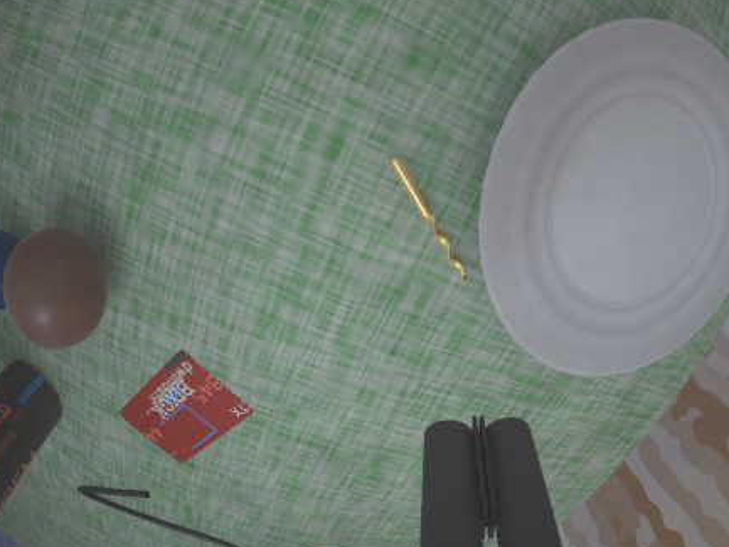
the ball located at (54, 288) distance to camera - 13.7 cm
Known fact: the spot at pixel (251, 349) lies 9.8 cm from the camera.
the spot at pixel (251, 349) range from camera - 9.8 cm
